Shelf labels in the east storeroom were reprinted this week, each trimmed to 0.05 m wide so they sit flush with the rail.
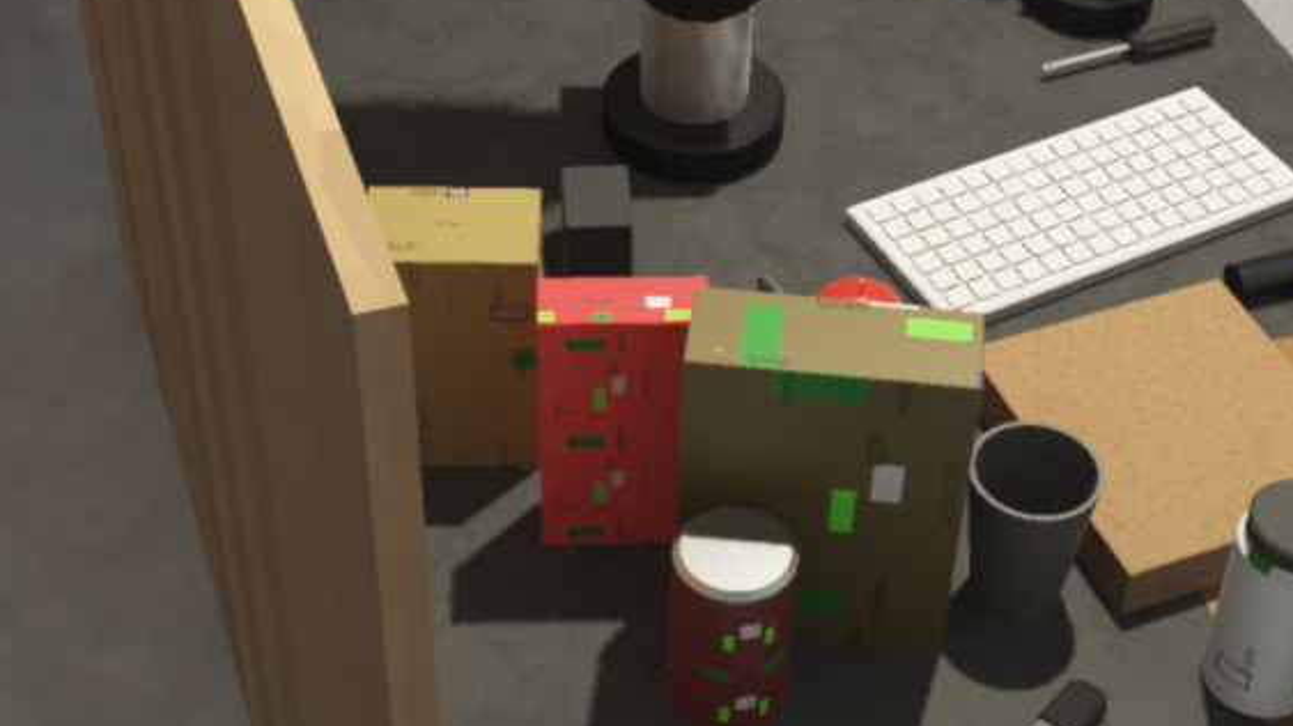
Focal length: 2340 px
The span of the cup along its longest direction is 0.11 m.
